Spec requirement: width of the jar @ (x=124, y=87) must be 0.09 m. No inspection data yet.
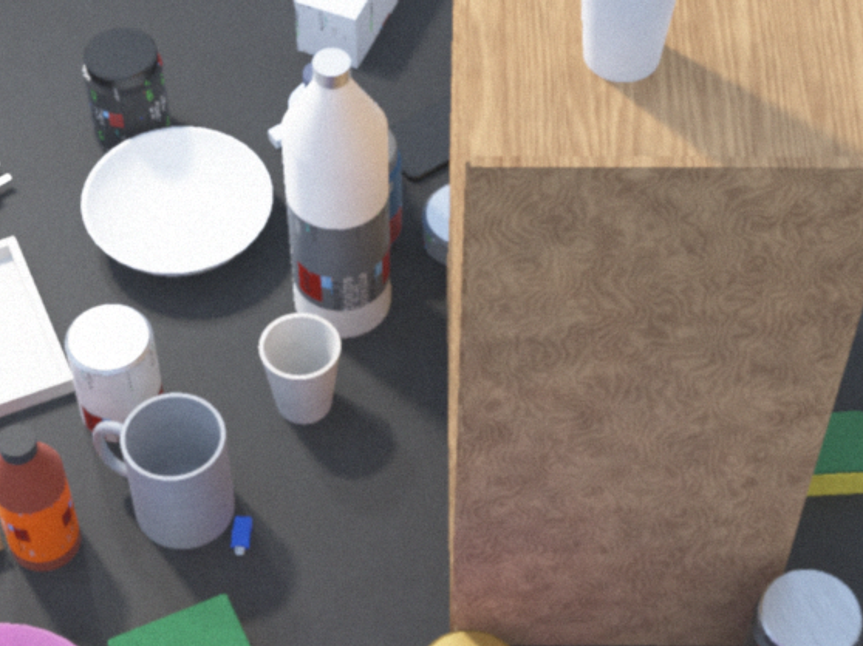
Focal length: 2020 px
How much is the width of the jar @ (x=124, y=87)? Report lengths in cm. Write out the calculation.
Depth ≈ 190.3 cm
Edge pixels: (87, 95), (164, 80)
Size in the image = sqrt((164 - 87)^2 + (95 - 80)^2) = 78 px
Actual size = depth * size in the image / focal length = 190.3 * 78 / 2020 = 7.3 cm
